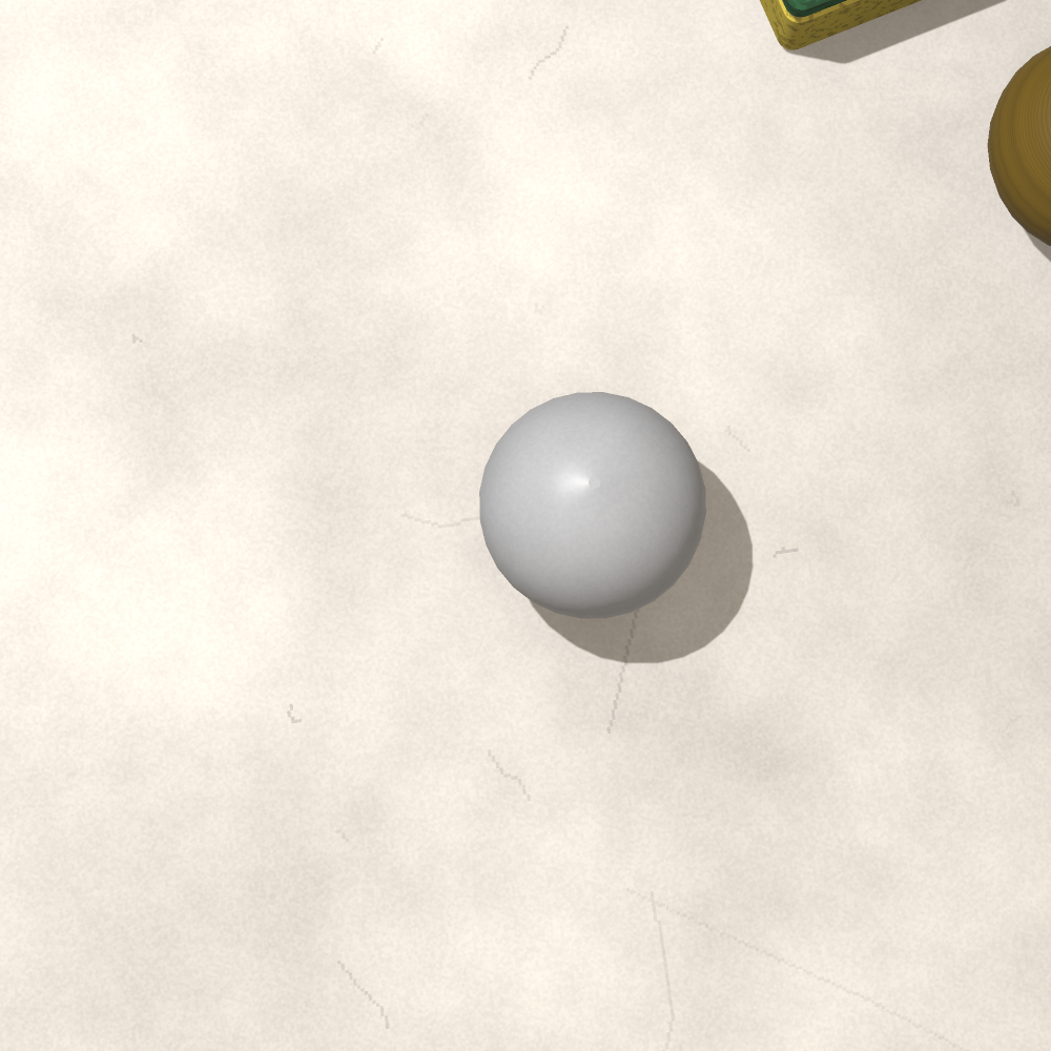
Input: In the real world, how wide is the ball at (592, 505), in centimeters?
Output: 4.2
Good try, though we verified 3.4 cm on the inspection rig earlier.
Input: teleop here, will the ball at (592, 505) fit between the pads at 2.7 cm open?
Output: no
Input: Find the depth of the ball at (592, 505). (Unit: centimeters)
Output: 42.9
